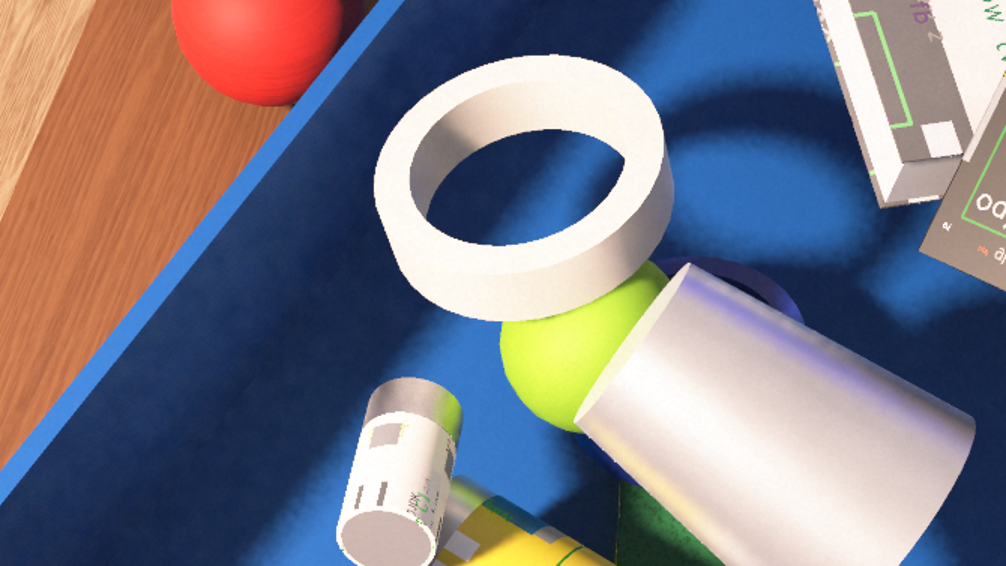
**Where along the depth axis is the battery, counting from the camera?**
27.7 inches

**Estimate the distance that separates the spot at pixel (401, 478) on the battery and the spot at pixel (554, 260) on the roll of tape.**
3.5 inches

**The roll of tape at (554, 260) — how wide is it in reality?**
3.9 inches

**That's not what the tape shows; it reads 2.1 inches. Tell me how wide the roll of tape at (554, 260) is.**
2.1 inches

